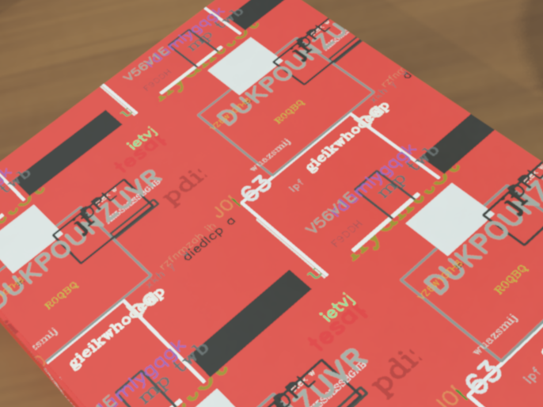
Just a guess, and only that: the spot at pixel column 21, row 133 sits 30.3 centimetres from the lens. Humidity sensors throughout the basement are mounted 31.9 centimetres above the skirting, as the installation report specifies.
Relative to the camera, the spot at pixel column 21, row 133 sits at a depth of 34.8 centimetres.
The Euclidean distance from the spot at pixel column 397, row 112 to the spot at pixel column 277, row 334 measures 7.1 centimetres.
